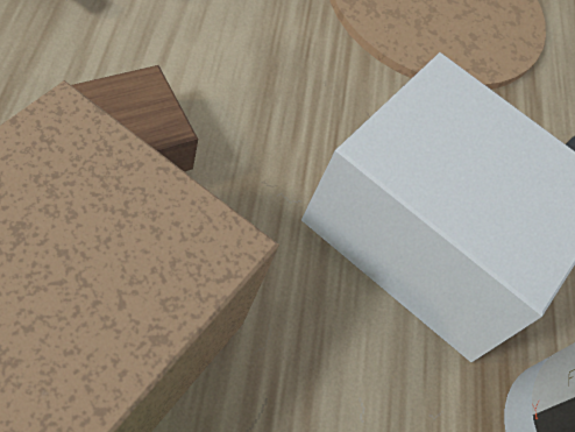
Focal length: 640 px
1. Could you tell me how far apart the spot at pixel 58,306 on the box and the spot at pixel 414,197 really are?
0.095m
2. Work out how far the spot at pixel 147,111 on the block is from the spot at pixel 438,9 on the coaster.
0.141m
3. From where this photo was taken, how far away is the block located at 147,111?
0.195m
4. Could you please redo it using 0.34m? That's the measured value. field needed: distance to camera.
0.34m
